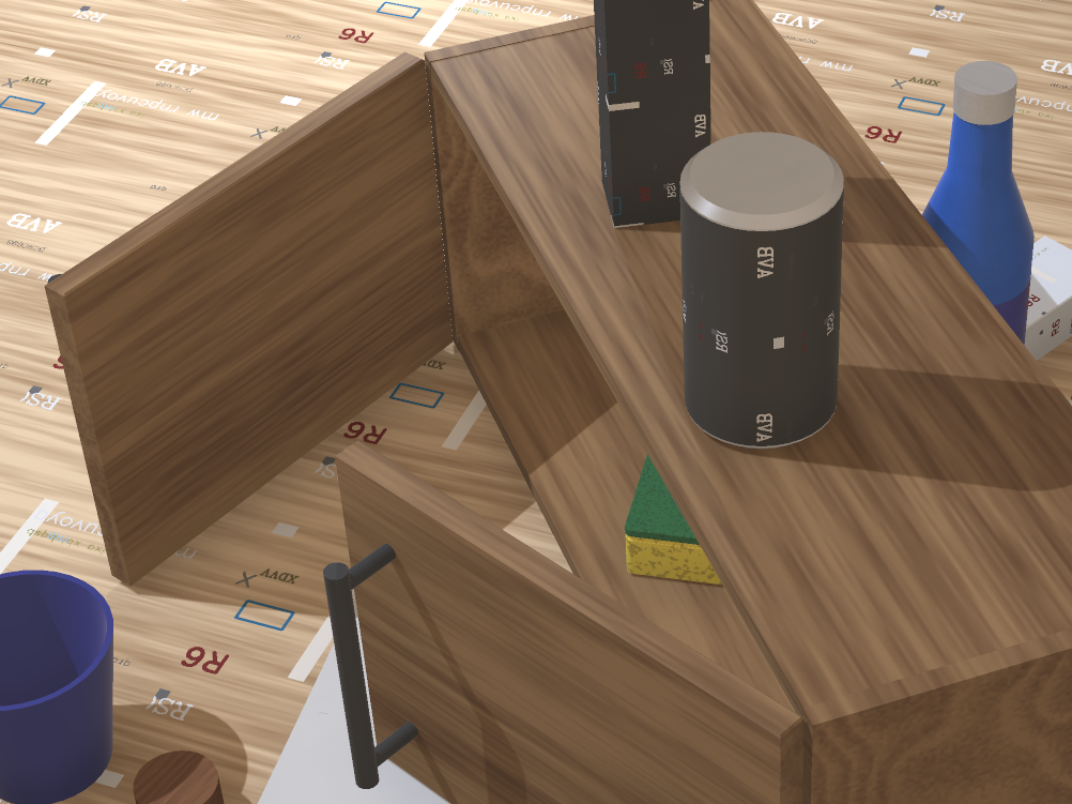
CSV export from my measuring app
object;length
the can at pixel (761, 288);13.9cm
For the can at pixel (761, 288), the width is 6.7cm.
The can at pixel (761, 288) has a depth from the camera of 105.9cm.
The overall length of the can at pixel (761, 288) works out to 13.9cm.
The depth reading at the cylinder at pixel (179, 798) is 121.7cm.
